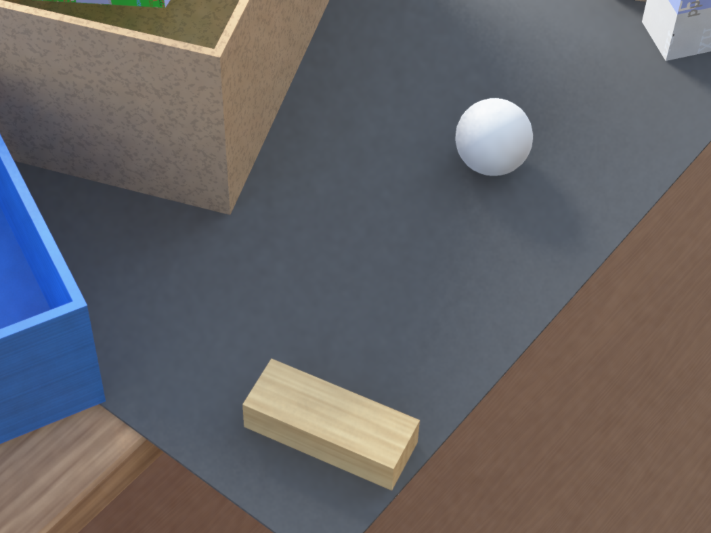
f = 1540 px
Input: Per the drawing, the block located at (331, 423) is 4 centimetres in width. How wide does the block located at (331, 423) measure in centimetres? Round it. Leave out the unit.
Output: 4
